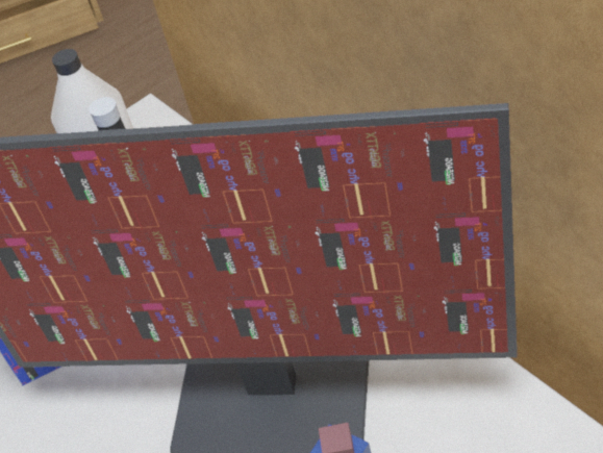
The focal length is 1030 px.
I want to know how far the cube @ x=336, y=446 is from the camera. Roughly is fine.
The cube @ x=336, y=446 sits about 0.92 m away.
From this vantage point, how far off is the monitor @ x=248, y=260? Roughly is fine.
Depth: 0.99 m.
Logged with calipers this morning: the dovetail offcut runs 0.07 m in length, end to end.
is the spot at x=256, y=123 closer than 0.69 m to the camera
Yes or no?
No.
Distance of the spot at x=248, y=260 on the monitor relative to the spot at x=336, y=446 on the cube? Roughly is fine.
They're about 0.2 m apart.
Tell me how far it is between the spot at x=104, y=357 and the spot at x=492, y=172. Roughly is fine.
Roughly 0.5 m.
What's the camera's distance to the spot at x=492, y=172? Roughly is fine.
It's 0.87 m away.
